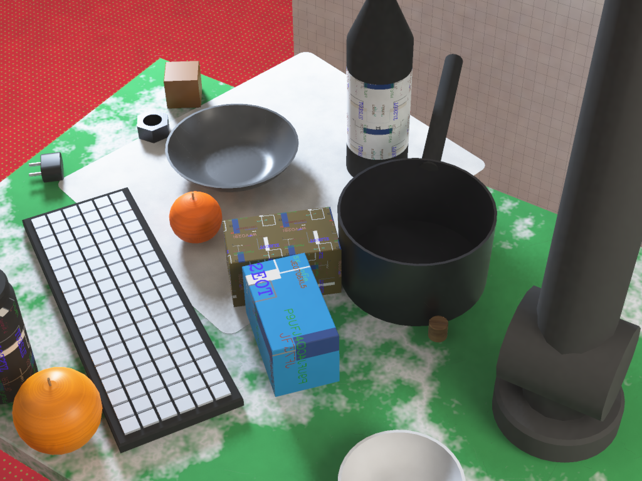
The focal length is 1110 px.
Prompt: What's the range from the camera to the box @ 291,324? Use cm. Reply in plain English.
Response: Around 110.2 centimetres.

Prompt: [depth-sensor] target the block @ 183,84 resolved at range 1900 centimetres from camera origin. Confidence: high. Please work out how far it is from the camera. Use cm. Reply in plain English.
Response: About 144.7 centimetres, going by the photo. Is 1900 centimetres a typo?

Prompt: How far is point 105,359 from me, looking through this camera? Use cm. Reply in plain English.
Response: It's 114.5 centimetres away.

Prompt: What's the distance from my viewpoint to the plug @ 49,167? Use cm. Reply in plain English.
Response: About 135.7 centimetres from the camera.

